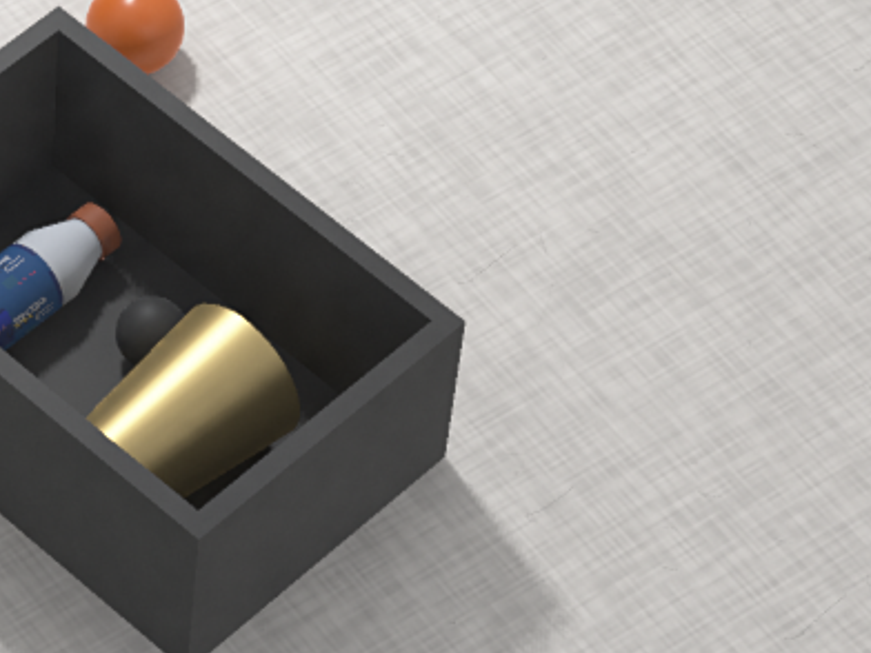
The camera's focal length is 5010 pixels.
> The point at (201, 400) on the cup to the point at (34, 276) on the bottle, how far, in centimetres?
approximately 14 cm
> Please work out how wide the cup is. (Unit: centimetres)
approximately 9 cm
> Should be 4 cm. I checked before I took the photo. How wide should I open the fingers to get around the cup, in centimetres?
4 cm
